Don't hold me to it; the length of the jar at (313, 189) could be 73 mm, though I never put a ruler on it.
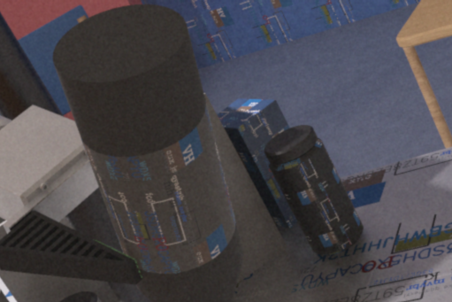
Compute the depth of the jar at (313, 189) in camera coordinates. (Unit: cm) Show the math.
True size ≈ 15.1 cm
Endpoints: (284, 130), (343, 250)
Apparent size = √((343 − 284)² + (250 − 130)²) = 134 px
Focal length ≈ 950 px
Depth = focal length × true size ÷ apparent size = 950 × 15.1 ÷ 134 = 107.1 cm
